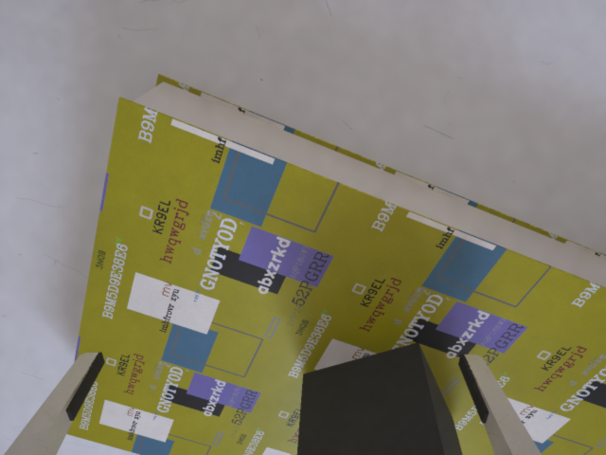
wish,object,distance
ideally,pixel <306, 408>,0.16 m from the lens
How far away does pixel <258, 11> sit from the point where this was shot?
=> 0.125 m.
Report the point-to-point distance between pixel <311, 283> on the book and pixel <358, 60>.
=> 0.069 m.
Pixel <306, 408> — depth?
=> 0.144 m.
